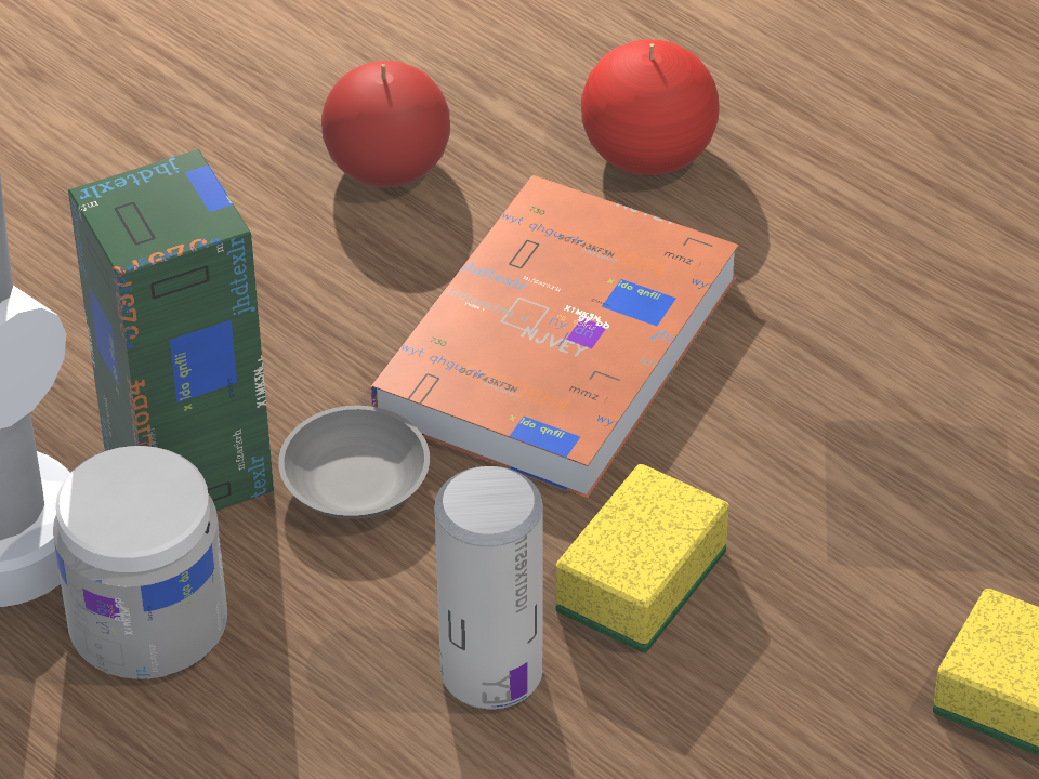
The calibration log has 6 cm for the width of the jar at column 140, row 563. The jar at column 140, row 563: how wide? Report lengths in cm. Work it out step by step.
Physical size = 6.0 cm (given)
There's nothing to calculate: the width is 6.0 cm.
